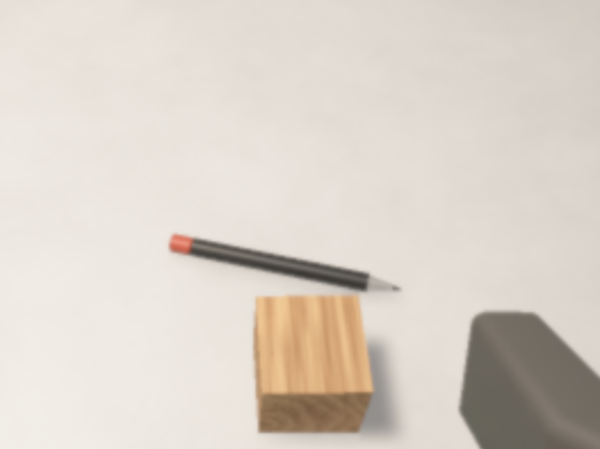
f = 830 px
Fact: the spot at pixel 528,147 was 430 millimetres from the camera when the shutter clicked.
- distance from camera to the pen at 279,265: 371 millimetres
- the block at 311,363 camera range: 312 millimetres
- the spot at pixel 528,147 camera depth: 430 millimetres
